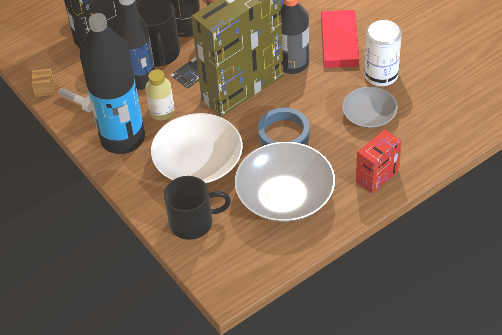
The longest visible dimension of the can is 0.13 m.
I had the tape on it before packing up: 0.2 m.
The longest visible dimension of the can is 0.2 m.
